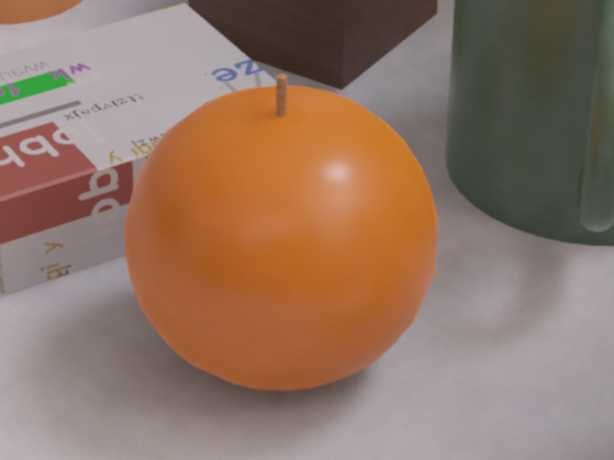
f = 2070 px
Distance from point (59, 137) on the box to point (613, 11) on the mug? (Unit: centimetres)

14.7 cm.

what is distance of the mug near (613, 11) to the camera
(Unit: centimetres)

50.4 cm.

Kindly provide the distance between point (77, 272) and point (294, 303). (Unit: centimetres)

9.9 cm.

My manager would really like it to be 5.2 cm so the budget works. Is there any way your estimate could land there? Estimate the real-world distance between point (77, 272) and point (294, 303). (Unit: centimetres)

9.9 cm.

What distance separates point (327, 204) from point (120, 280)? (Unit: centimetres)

9.7 cm.

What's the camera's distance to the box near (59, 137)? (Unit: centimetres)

54.2 cm.

